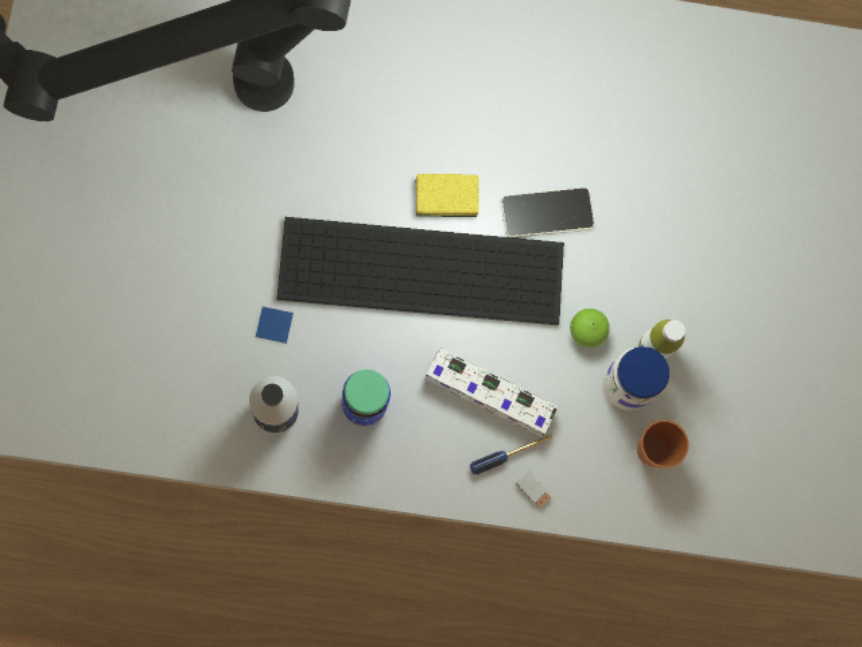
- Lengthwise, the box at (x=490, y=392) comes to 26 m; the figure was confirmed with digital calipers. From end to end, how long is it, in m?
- 26 m can't be right. It looks like about 0.2 m.
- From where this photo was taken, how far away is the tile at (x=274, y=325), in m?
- 2.23 m
